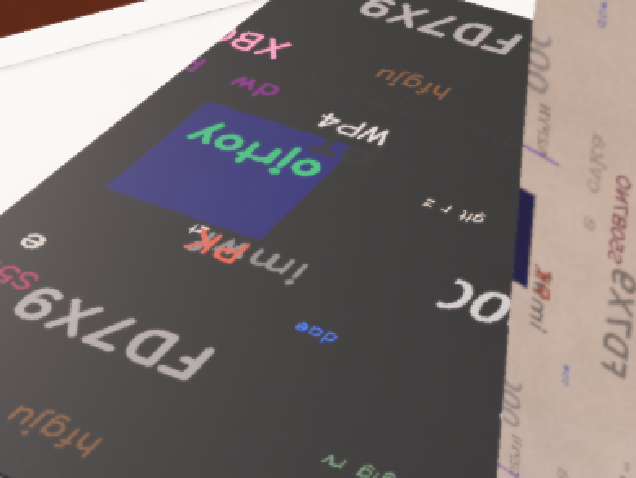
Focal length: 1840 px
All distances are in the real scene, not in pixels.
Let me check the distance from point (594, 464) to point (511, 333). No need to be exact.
2 cm
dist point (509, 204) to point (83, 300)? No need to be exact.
My estimate is 9 cm.
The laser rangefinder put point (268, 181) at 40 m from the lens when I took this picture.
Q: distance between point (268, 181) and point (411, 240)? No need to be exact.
Estimated: 4 cm.
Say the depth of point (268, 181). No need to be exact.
It looks closer to 40 cm, so I'd double-check that 40 m.
